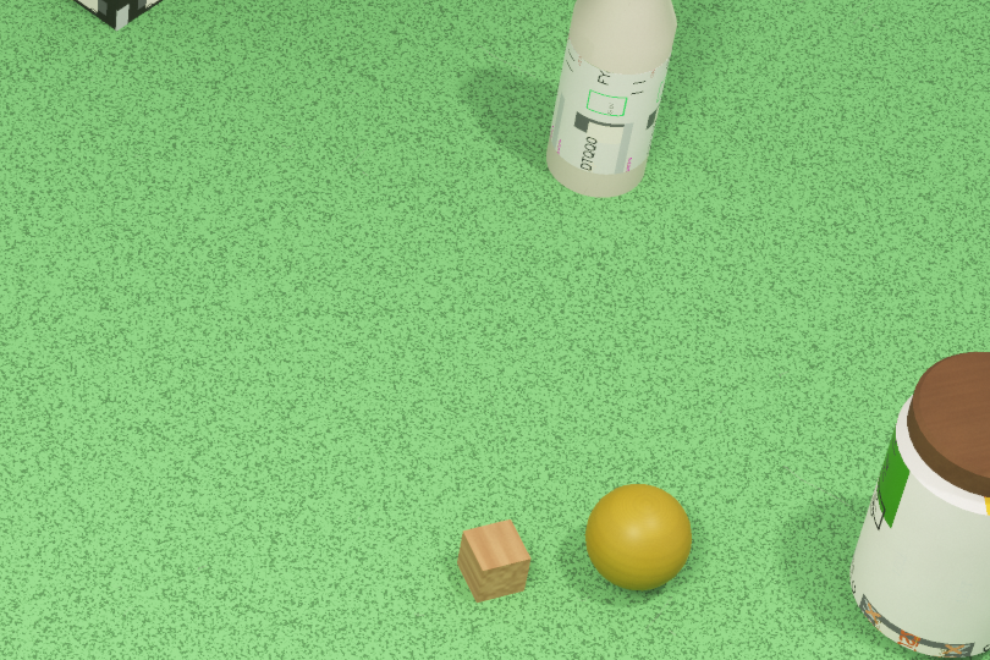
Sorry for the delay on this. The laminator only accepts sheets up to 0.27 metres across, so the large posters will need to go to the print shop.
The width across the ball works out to 0.04 metres.
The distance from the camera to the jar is 1.25 metres.
